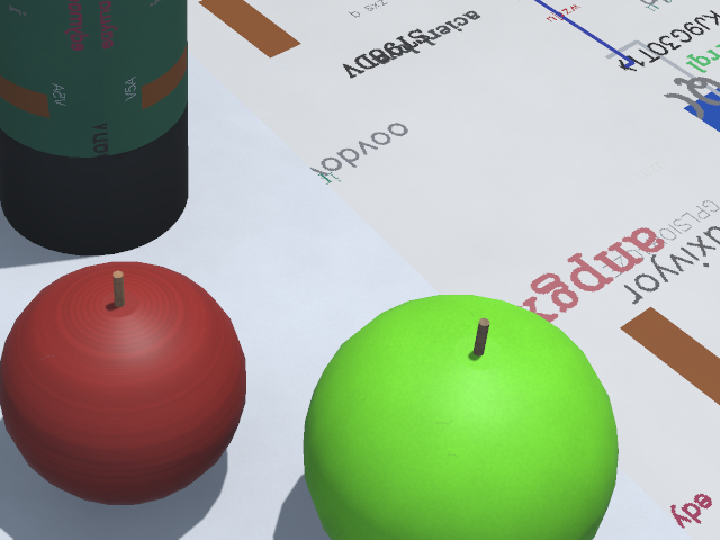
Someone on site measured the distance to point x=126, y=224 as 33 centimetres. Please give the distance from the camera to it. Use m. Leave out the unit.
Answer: 0.33
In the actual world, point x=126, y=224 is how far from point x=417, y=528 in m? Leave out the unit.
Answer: 0.119
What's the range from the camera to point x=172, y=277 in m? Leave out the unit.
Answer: 0.276
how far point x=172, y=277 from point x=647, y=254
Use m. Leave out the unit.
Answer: 0.126
